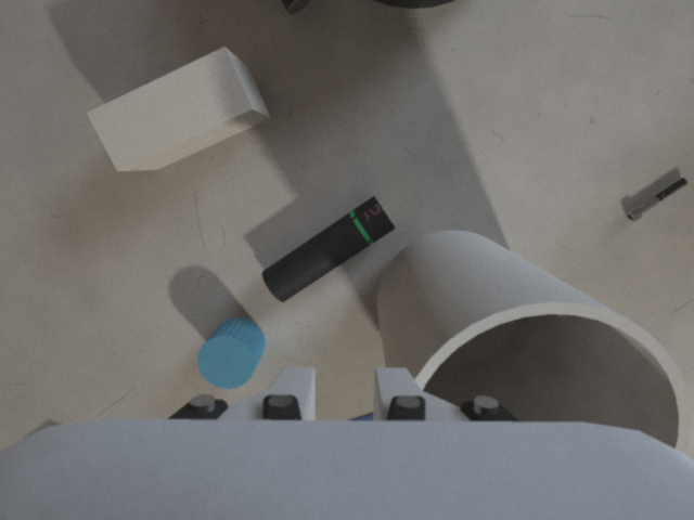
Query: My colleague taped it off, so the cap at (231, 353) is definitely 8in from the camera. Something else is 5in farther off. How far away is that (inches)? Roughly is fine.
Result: 13in
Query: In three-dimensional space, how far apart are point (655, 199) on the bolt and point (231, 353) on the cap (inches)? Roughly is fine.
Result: 8in
